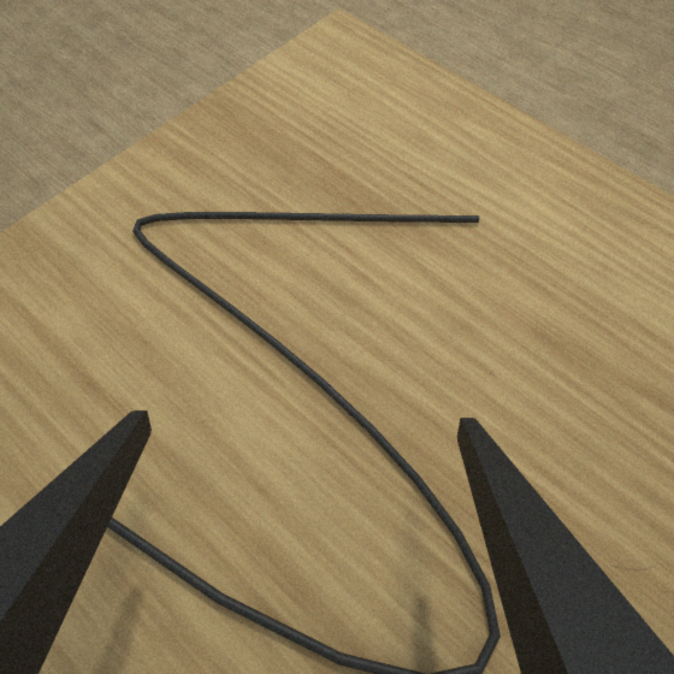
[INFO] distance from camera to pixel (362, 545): 189 mm.
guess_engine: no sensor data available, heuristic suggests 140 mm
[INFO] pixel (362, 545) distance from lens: 189 mm.
